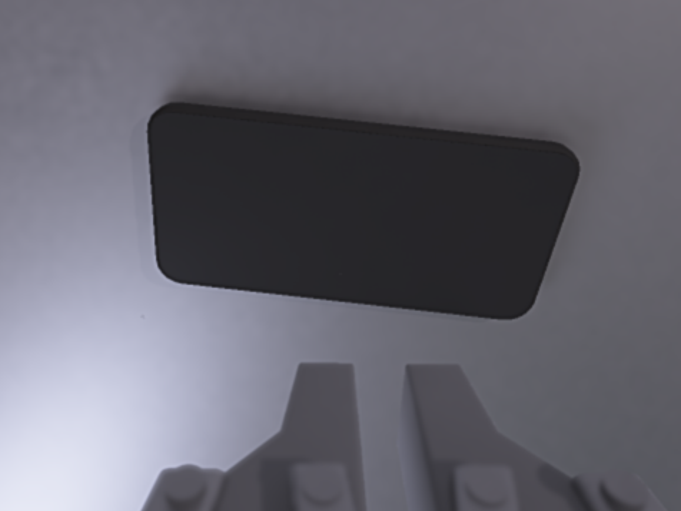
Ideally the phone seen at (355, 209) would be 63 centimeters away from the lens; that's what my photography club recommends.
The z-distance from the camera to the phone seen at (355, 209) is 19.5 centimeters.
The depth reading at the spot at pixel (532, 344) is 23.4 centimeters.
